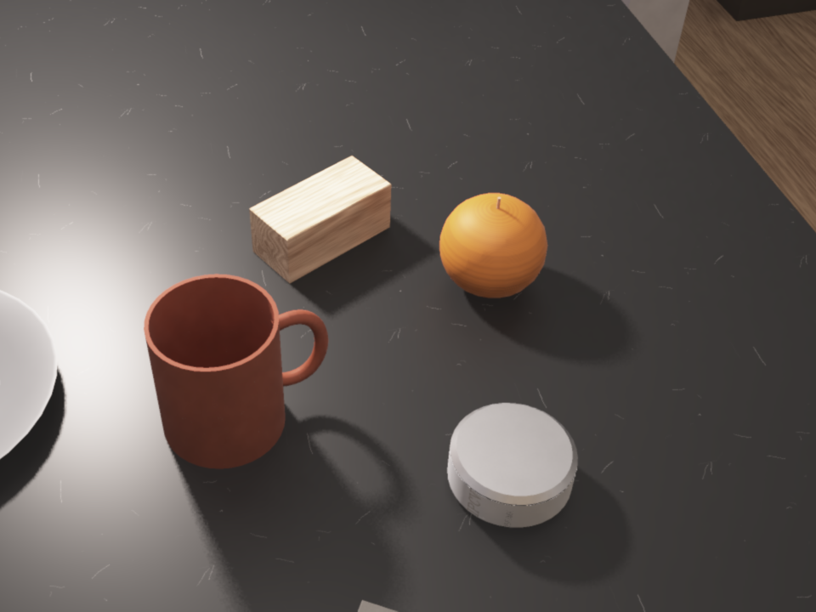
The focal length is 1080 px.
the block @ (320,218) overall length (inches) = 4.9
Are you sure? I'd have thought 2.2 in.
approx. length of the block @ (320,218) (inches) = 4.9
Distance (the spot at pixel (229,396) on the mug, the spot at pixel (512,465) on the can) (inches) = 7.5
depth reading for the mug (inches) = 27.8
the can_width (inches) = 3.2
